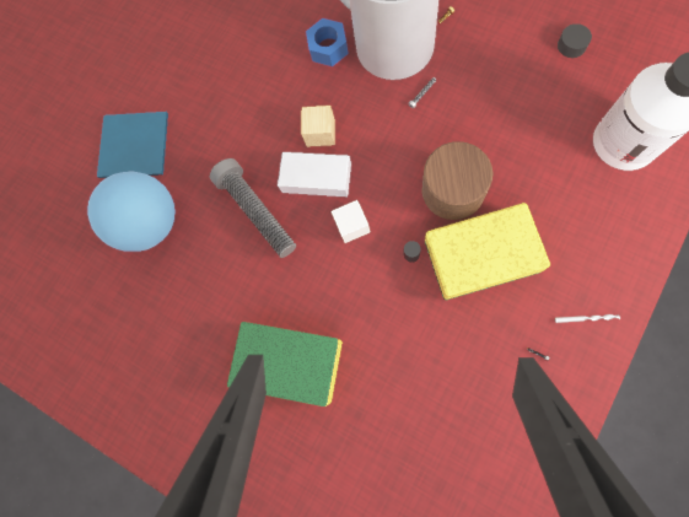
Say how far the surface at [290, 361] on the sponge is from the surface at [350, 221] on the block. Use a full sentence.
The segment joining the surface at [290, 361] on the sponge and the surface at [350, 221] on the block has a length of 134 mm.
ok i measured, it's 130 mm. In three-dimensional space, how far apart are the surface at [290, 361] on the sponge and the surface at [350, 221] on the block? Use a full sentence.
A straight line from the surface at [290, 361] on the sponge to the surface at [350, 221] on the block would be 130 mm long.
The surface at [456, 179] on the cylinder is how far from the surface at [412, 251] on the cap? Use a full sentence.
The segment joining the surface at [412, 251] on the cap and the surface at [456, 179] on the cylinder has a length of 71 mm.
